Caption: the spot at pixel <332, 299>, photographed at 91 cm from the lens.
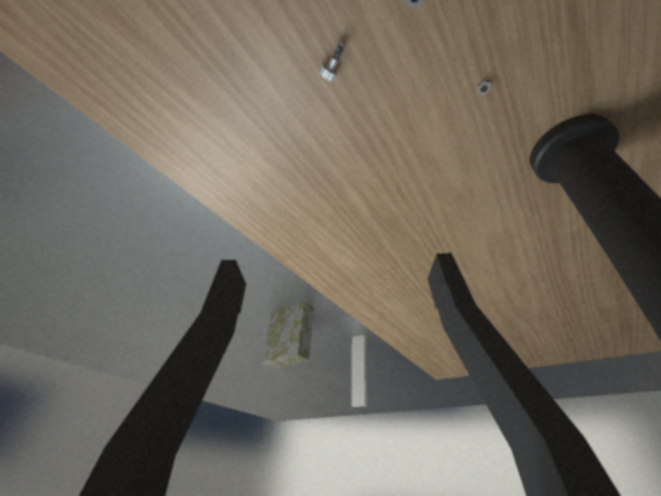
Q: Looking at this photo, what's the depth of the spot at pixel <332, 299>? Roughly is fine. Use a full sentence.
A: The distance from the camera to the spot at pixel <332, 299> is 91 cm.
